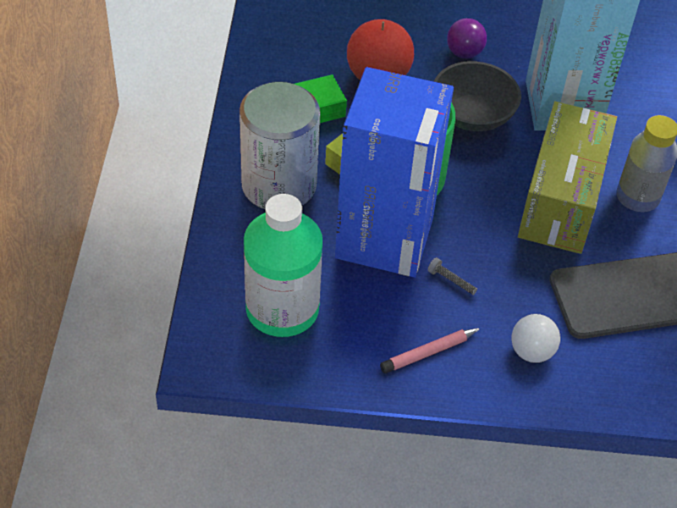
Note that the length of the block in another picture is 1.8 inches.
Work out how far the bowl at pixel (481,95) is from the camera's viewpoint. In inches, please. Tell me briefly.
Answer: That's 52.5 inches.
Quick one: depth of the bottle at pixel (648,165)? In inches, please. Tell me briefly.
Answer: 47.2 inches.
